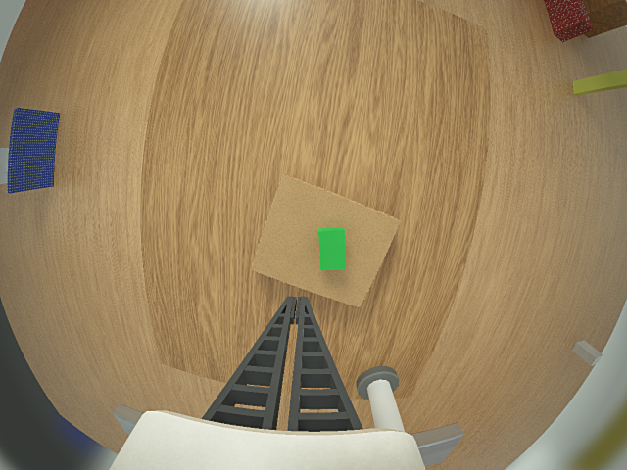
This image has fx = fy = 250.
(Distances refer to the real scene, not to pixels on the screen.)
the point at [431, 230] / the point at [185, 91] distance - 46.7 centimetres
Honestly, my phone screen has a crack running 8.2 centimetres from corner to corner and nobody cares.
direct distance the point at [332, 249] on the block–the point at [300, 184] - 9.6 centimetres
